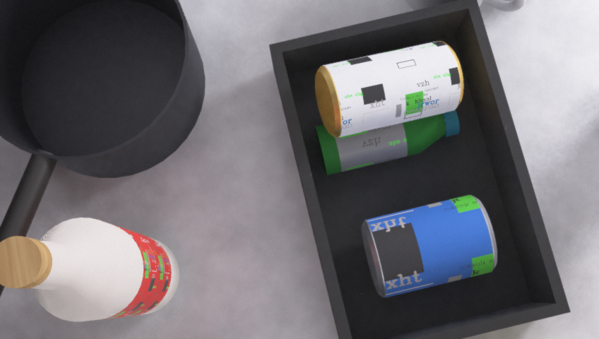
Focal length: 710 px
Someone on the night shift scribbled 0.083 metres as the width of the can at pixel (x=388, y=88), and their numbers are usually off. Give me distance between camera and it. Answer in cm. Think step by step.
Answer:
Real size: about 6.3 cm
Edge pixels: (382, 53), (397, 123)
Size in pixels = sqrt((397 - 382)^2 + (123 - 53)^2) = 72 px
Distance from the camera = focal length * real size / size in pixels = 710 * 6.3 / 72 = 62.1 cm
